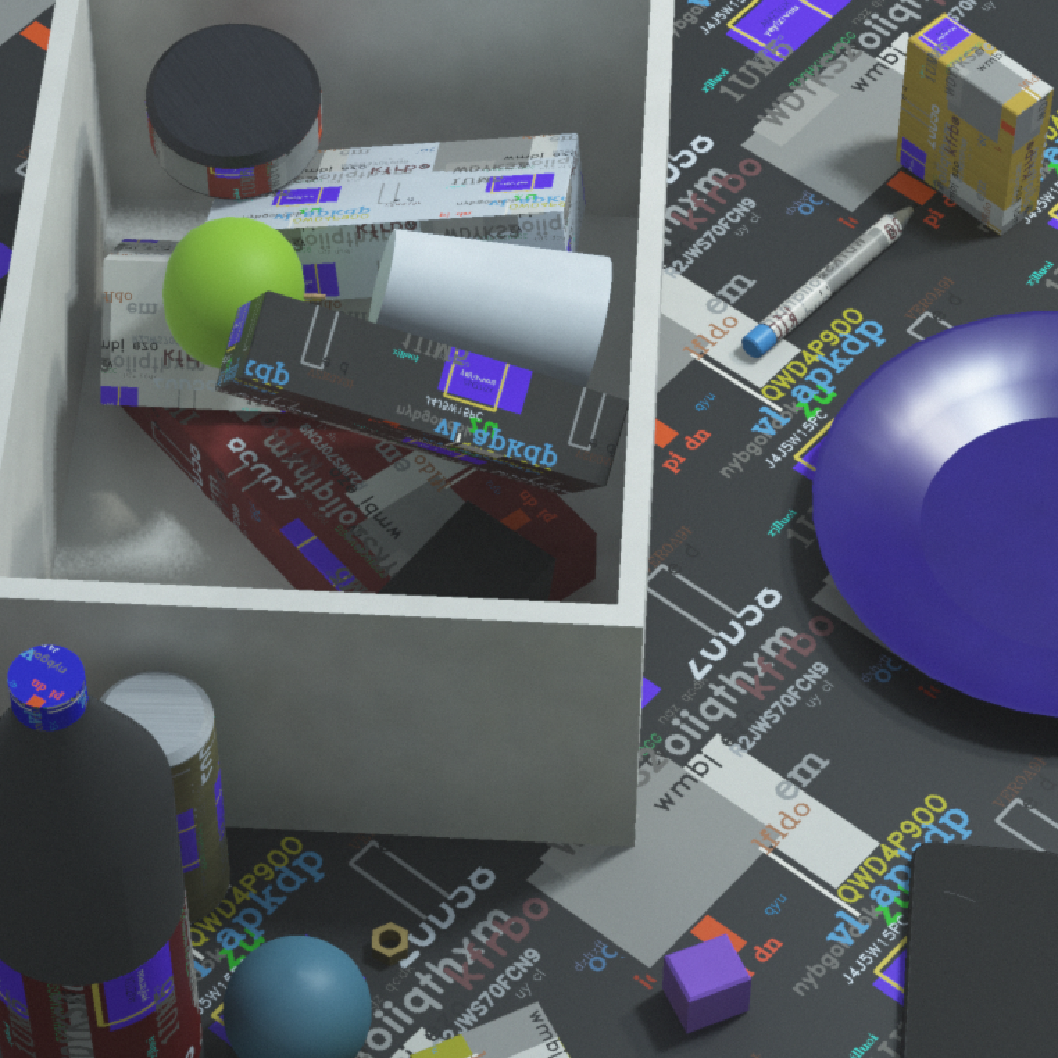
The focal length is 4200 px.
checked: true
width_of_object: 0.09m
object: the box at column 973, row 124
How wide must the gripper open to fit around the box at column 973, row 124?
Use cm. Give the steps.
Real size = 9.0 cm (from the question)
So the width is 9.0 cm.
